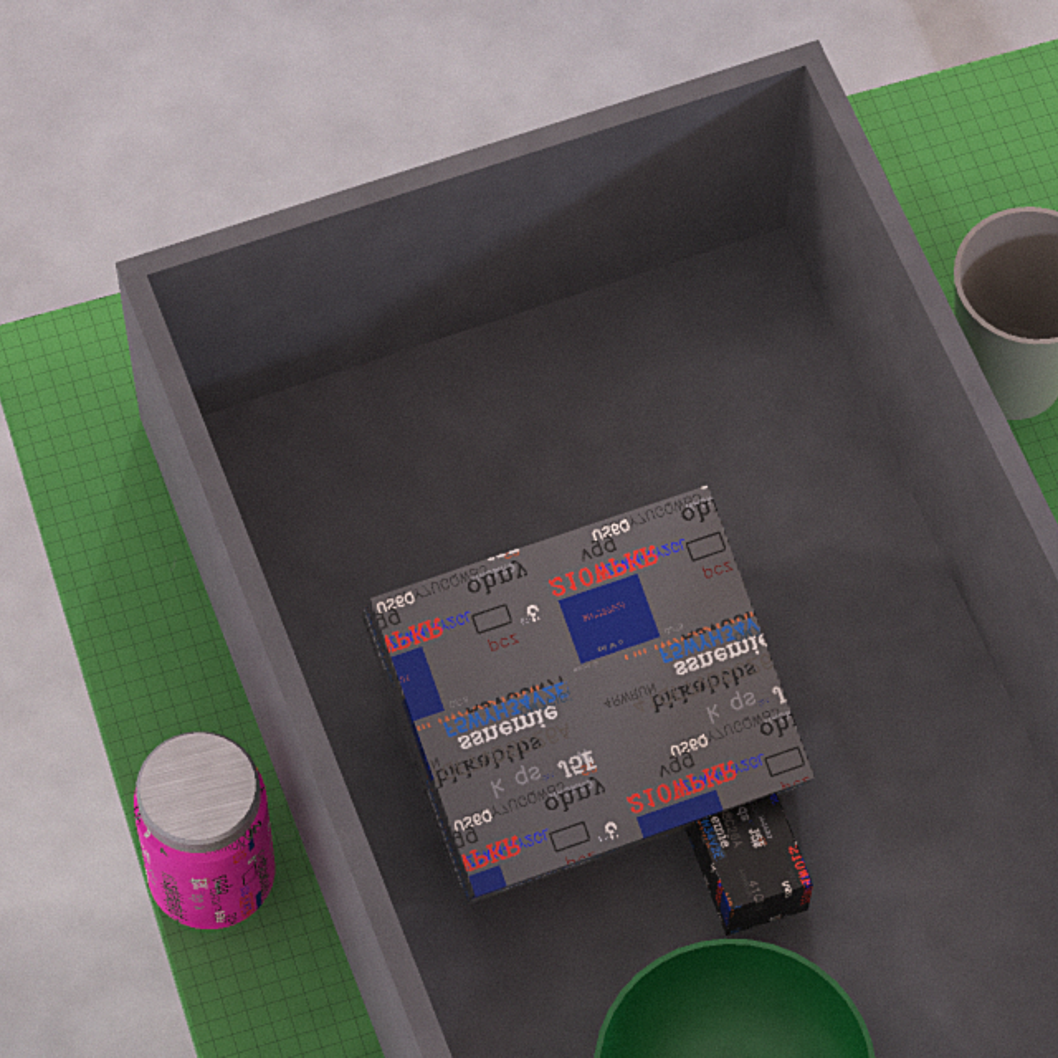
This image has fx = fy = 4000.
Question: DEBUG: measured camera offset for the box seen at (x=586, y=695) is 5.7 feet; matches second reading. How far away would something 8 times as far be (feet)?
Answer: 45.6 feet.

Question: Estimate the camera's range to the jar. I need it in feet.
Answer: ~5.5 feet.

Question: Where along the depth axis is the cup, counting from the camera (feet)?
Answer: ~6.2 feet.

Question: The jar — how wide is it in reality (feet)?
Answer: ~0.2 feet.

